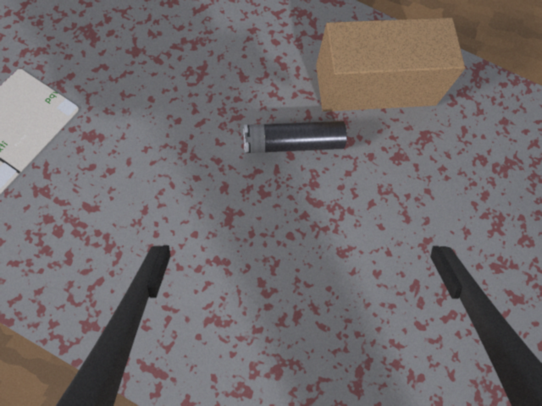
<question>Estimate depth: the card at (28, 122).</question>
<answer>Around 29 centimetres</answer>
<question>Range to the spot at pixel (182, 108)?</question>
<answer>Around 29.9 centimetres</answer>
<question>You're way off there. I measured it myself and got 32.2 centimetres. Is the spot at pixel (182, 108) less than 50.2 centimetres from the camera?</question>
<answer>Yes</answer>
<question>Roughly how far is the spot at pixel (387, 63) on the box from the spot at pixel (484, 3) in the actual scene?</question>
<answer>Around 15.1 centimetres</answer>
